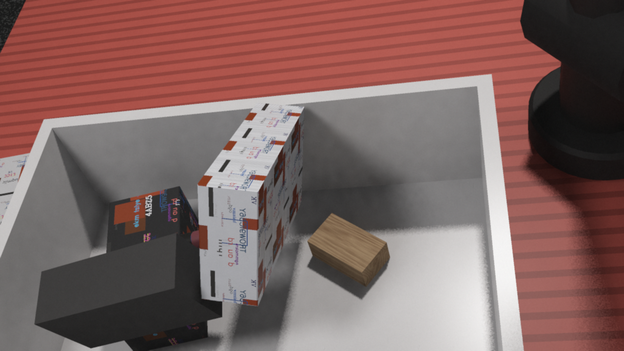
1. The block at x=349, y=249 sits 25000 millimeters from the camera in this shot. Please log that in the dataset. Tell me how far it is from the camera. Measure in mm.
It looks closer to 633 millimeters, so I'd double-check that 25000 millimeters.
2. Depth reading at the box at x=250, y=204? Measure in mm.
It's 478 millimeters away.
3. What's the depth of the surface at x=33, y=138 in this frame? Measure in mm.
854 millimeters or so.
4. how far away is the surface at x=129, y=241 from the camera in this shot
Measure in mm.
It's about 628 millimeters away.
